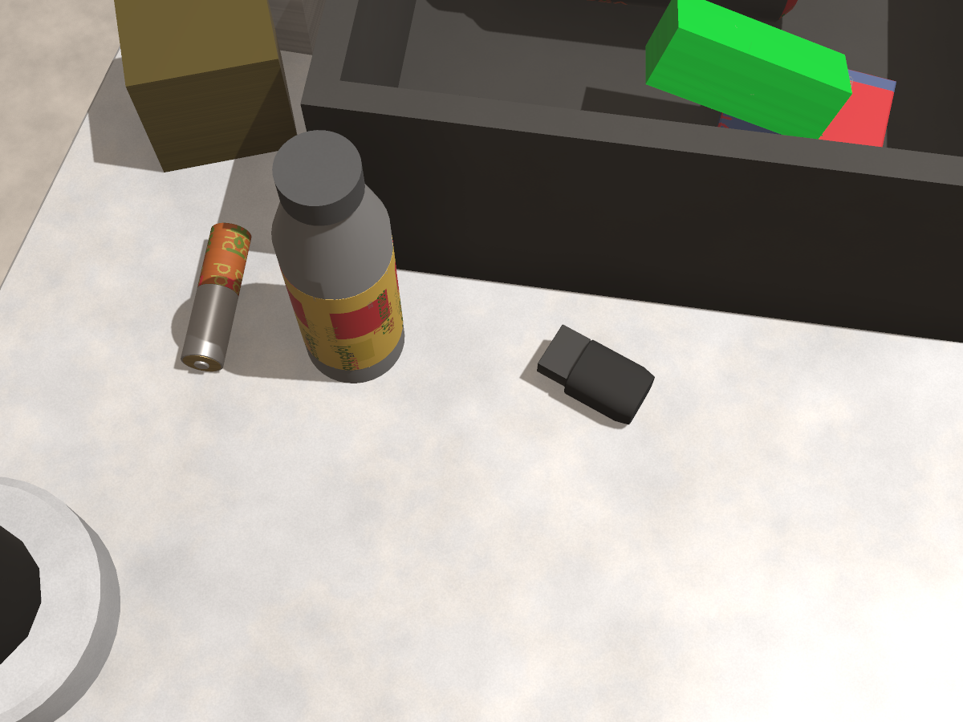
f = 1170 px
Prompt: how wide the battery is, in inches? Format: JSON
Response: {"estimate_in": 0.7}

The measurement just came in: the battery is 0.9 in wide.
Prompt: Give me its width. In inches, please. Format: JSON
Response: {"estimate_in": 0.9}

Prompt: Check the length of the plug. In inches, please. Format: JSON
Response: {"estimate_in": 2.3}

